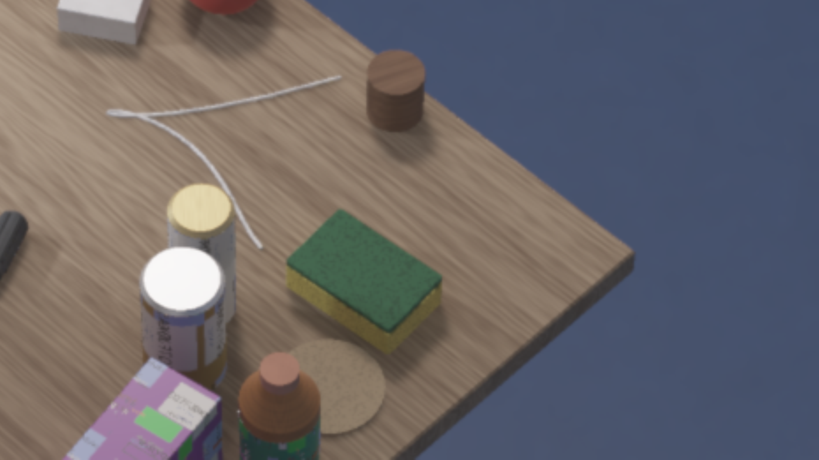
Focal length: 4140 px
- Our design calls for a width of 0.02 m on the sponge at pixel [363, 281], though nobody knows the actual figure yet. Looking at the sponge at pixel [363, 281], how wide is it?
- 0.08 m
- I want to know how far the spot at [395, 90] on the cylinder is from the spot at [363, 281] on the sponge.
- 0.18 m
